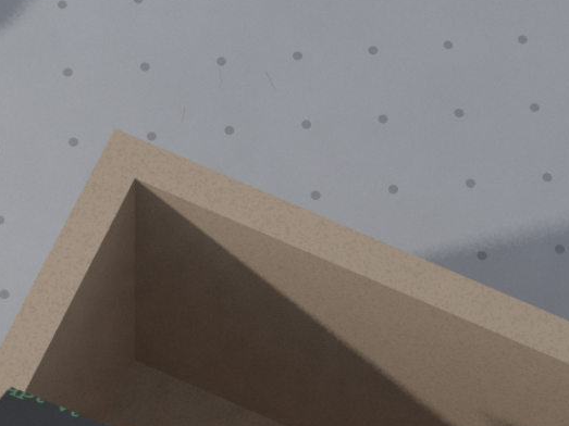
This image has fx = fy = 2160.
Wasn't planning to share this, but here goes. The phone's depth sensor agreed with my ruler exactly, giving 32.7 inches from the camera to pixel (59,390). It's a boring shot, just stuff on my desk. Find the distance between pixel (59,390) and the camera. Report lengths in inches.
The depth is 32.7 inches.
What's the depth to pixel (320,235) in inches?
The camera is 31.3 inches from pixel (320,235).
